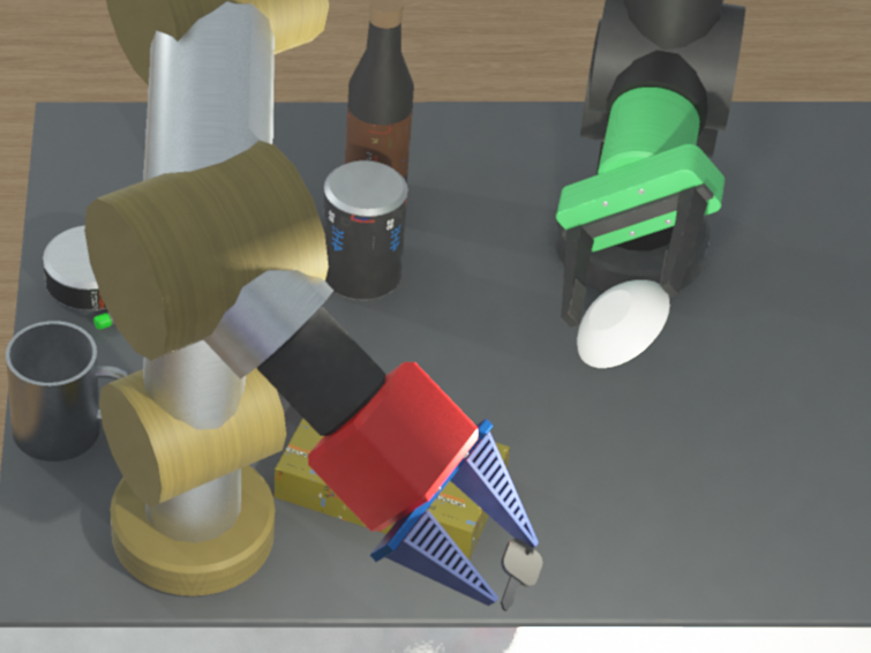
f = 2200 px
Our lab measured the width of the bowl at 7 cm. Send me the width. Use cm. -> 7 cm
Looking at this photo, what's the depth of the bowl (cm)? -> 146 cm
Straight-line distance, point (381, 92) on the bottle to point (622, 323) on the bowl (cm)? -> 36 cm
